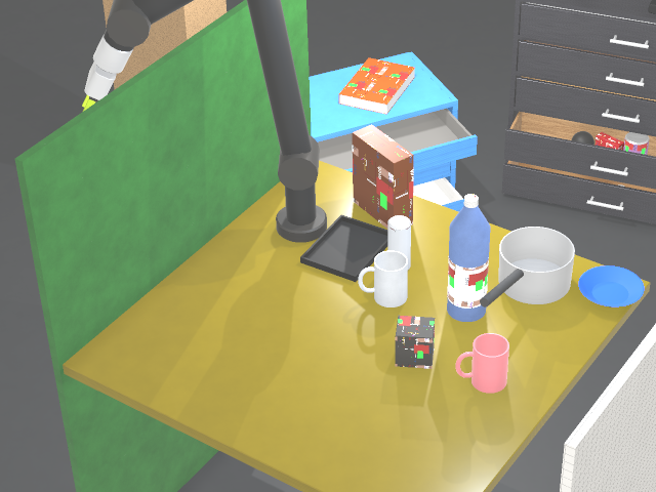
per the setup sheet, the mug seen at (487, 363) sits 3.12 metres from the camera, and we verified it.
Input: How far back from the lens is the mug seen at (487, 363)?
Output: Depth: 3.12 metres.
